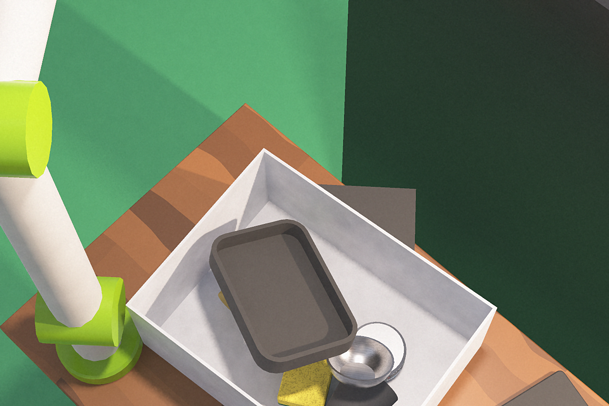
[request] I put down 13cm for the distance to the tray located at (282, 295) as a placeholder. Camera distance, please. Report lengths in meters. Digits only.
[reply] 1.56
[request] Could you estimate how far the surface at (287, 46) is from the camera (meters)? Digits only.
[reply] 2.93
